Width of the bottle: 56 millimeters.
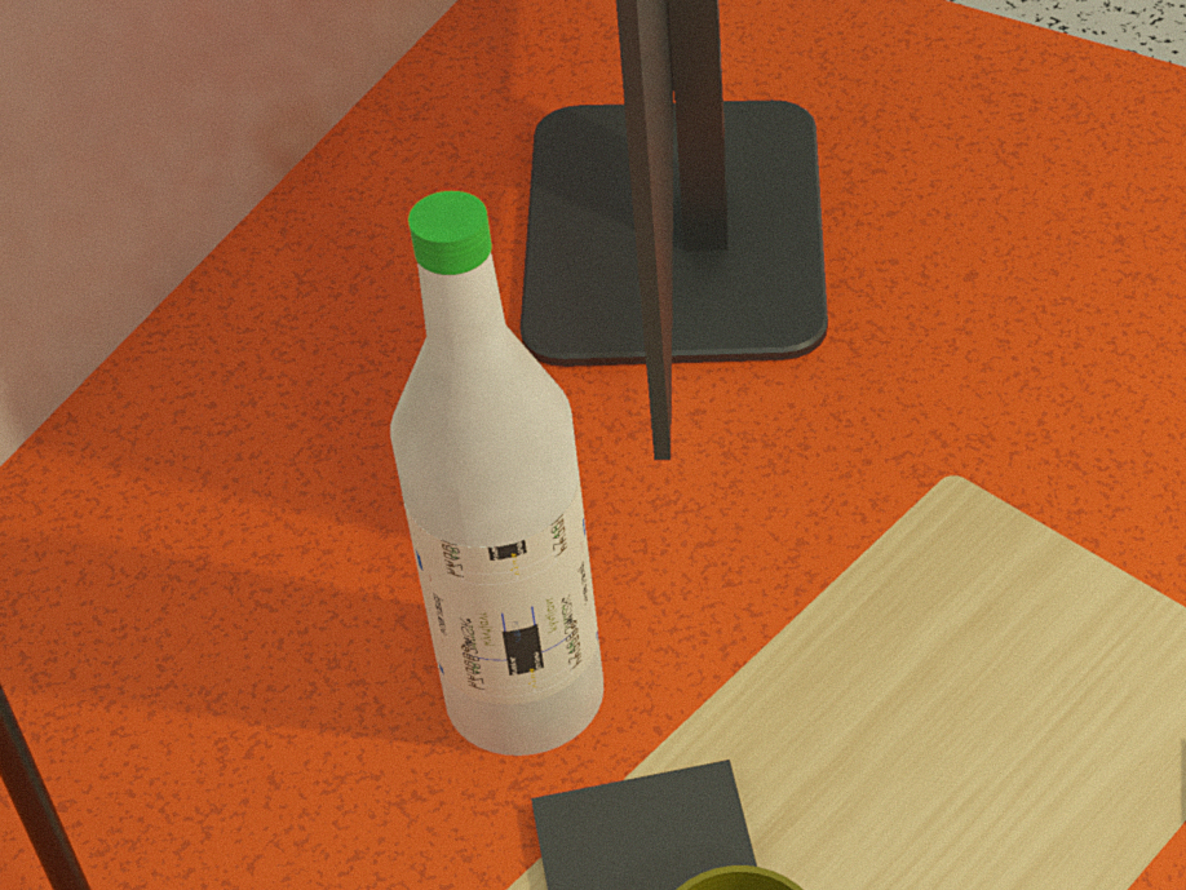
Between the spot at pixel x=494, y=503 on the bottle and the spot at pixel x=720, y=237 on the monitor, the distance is 295 millimeters.
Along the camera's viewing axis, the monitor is 990 millimeters out.
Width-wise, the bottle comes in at 56 millimeters.
